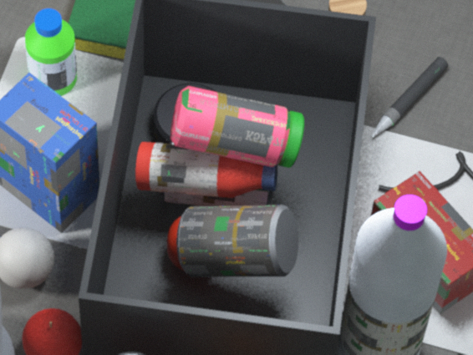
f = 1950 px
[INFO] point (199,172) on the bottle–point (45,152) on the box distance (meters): 0.17
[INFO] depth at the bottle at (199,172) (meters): 2.07
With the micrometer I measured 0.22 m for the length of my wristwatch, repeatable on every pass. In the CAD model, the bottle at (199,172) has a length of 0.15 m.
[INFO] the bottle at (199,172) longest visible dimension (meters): 0.15
